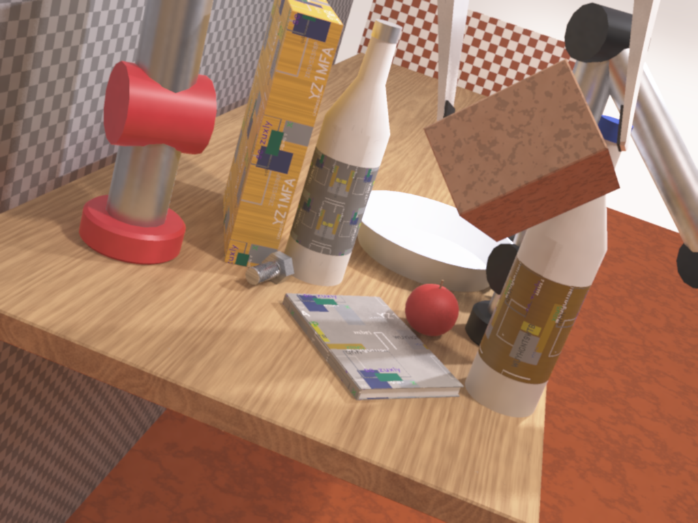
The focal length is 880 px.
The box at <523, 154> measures 7 cm across.
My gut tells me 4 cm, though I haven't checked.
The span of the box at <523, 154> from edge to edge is 7 cm.
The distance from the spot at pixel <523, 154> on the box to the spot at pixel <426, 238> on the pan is 87 cm.
